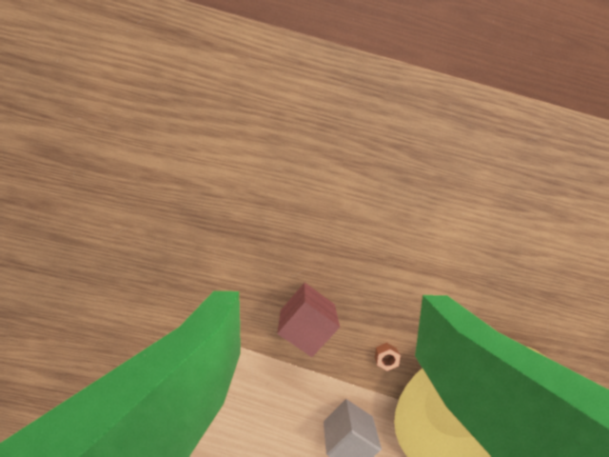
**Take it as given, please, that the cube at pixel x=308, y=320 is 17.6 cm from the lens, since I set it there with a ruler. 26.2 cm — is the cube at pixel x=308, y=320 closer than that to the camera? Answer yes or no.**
yes

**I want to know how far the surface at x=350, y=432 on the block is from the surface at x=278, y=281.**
12.1 cm

